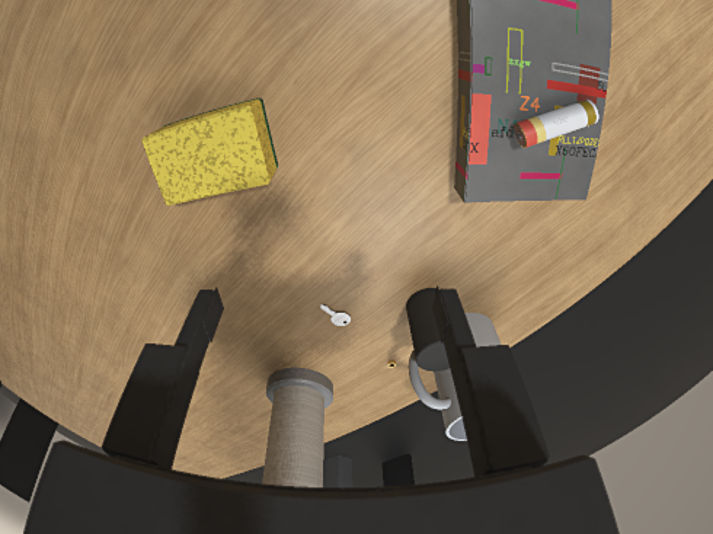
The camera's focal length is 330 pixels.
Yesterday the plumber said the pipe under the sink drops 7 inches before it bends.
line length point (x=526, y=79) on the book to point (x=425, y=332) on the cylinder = 9 inches
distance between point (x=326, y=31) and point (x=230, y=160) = 4 inches
